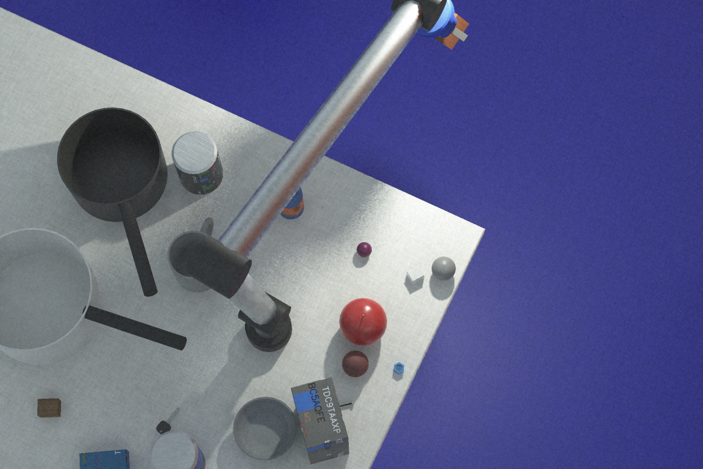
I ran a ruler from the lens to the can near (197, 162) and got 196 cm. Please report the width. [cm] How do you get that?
Depth = 196.0 cm (your figure)
Opposite edges: (176, 169), (219, 157)
Size in the image = √((219 - 176)² + (169 - 157)²) = 45 px
Focal length ≈ 1390 px
Physical size = depth × size in the image / focal length = 196.0 × 45 / 1390 = 6.3 cm
